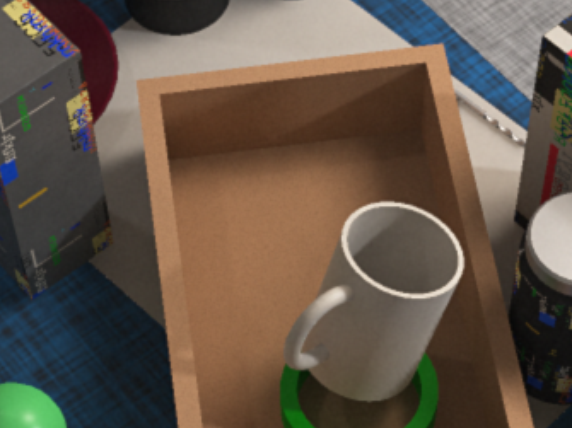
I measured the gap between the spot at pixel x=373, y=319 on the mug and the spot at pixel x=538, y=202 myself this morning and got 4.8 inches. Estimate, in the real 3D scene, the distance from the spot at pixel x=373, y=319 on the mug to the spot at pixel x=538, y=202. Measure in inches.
4.8
